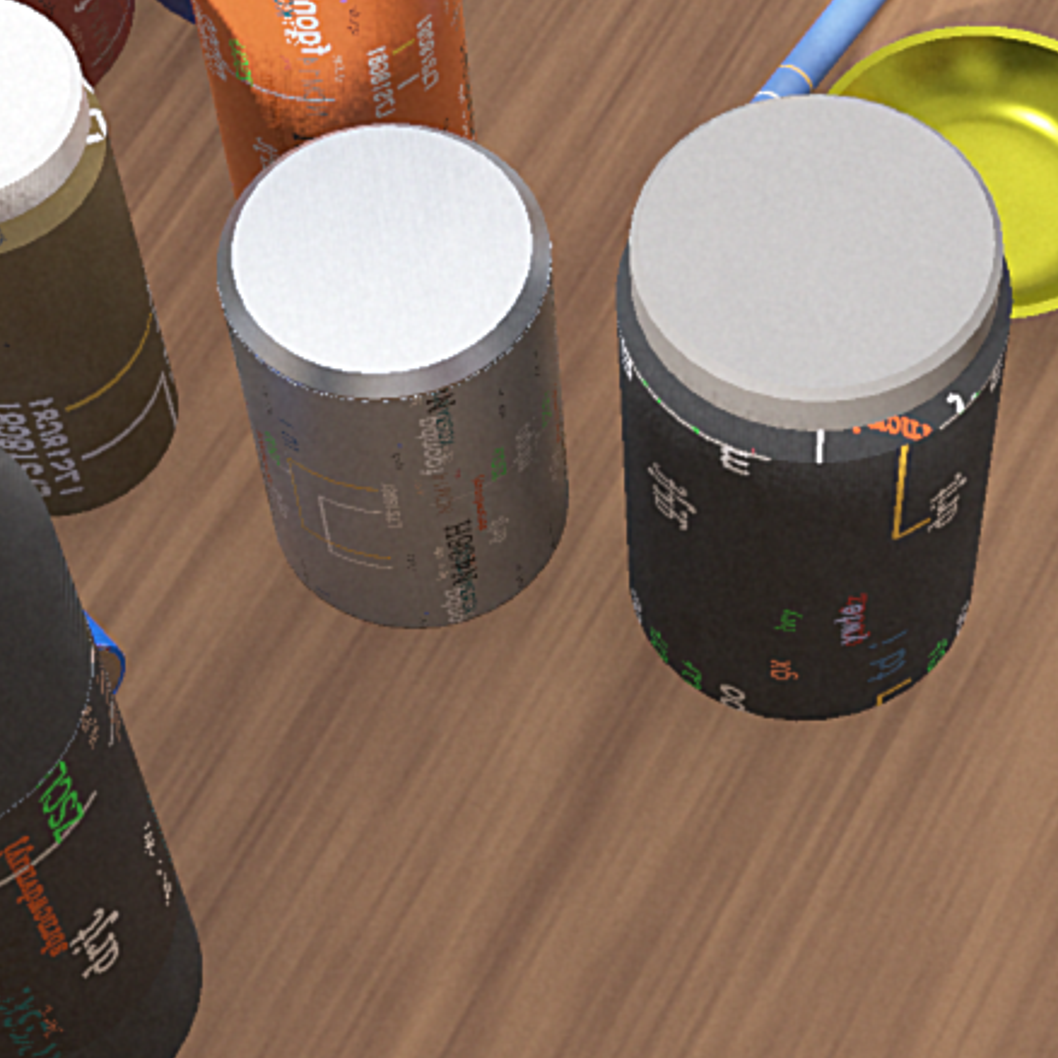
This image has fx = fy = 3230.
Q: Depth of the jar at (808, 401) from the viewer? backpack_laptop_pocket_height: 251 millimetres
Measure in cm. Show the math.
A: Physical size ≈ 8.0 cm
Edge pixels: (622, 407), (998, 407)
Size in pixels = 998 - 622 = 376 px
Depth = focal length * physical size / size in pixels = 3230 * 8.0 / 376 = 68.7 cm
